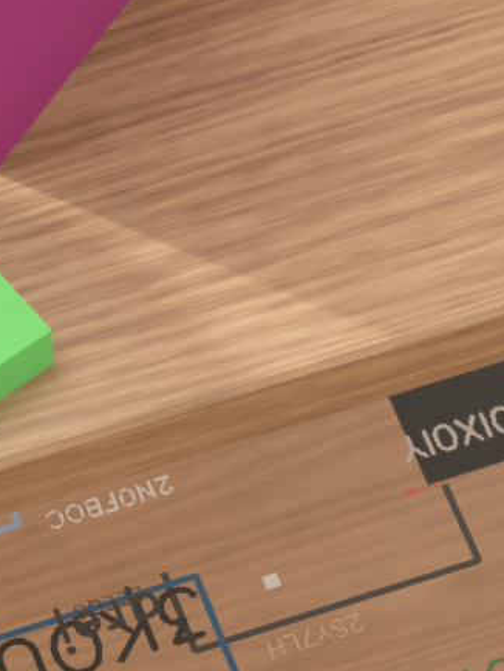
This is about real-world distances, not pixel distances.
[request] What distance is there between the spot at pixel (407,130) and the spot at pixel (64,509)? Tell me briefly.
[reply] Roughly 33.6 inches in a straight line.
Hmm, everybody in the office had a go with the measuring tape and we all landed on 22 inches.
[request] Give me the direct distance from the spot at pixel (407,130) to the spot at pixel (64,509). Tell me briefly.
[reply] Based on your figure, 22 inches.
